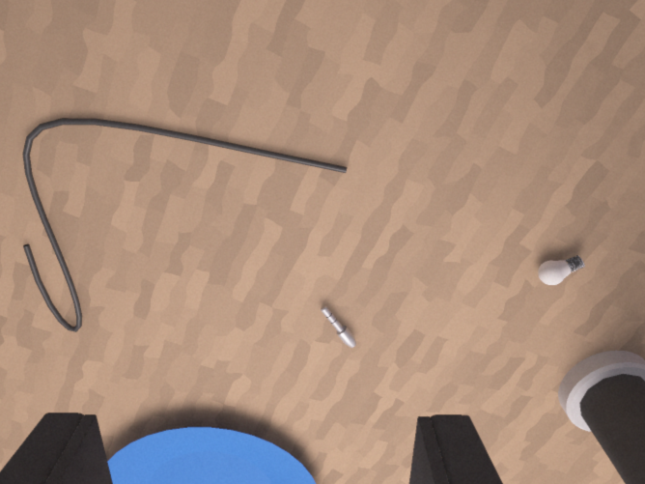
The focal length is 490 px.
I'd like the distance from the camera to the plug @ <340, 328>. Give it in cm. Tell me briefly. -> The camera is separated from the plug @ <340, 328> by 43.9 cm.
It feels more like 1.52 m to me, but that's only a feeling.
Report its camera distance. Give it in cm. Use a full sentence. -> Along the camera's viewing axis, the plug @ <340, 328> is 43.9 cm out.
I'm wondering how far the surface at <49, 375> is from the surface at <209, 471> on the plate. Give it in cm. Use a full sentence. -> As the crow flies, the surface at <209, 471> on the plate to the surface at <49, 375> is 19.3 cm.
